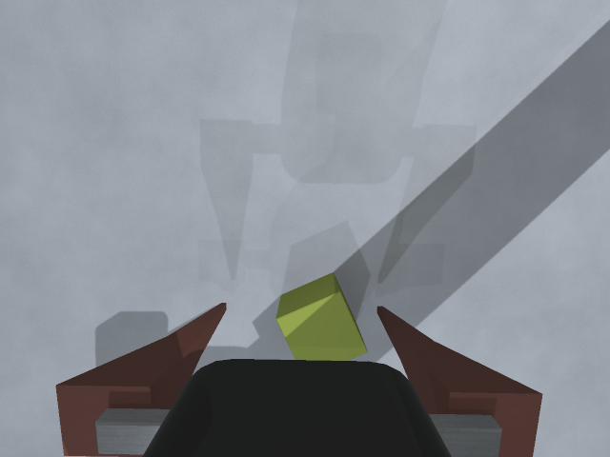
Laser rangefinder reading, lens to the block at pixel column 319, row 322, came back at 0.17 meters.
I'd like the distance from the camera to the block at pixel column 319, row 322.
That's 0.17 meters.

